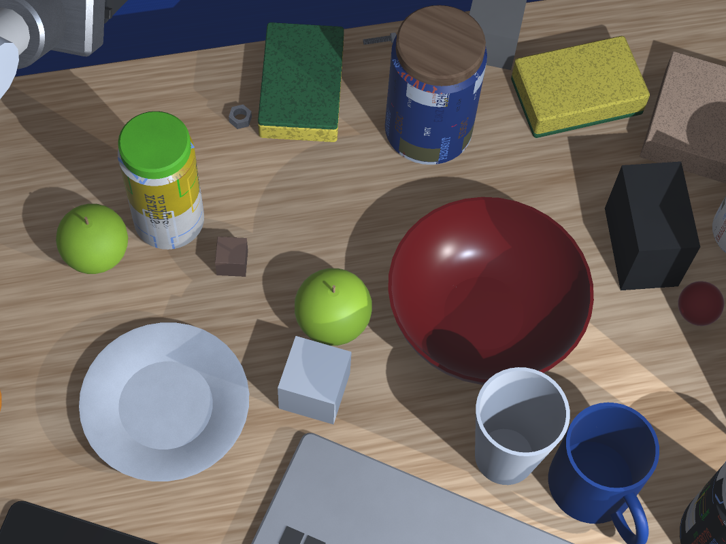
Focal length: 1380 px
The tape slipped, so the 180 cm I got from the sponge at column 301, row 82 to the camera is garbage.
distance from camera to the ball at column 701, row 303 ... 120.7 cm
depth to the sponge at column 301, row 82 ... 130.3 cm
